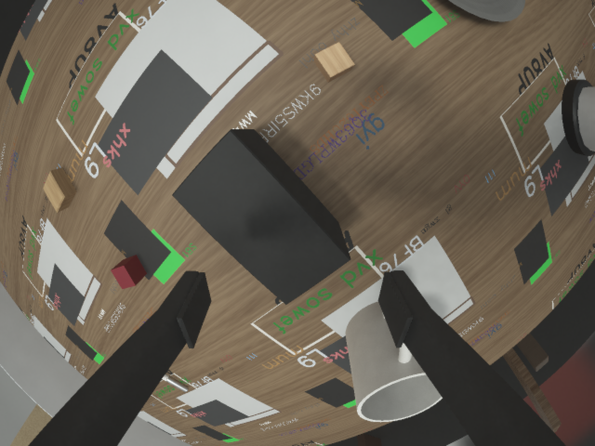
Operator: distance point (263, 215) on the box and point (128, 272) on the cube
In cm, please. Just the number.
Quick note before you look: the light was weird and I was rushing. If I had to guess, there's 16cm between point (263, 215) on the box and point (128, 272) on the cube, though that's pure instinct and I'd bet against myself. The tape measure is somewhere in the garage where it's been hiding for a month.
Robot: 16.6
